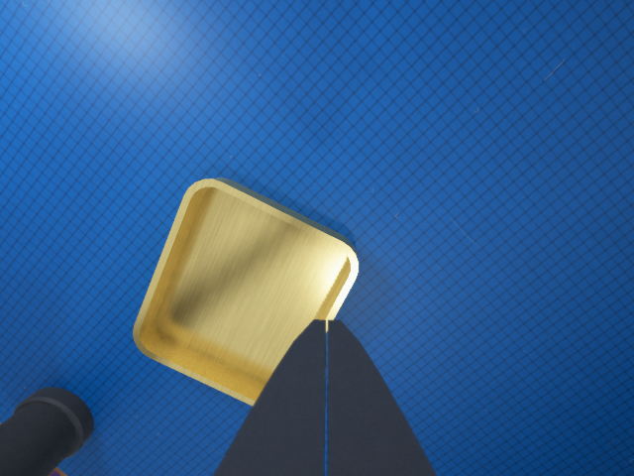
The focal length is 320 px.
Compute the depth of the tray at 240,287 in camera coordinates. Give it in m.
0.343 m
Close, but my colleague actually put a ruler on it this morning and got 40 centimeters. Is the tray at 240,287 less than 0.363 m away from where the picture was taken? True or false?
False
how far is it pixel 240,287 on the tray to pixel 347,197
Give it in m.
0.173 m
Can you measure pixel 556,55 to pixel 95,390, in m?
0.702 m
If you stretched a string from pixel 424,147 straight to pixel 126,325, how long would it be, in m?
0.44 m
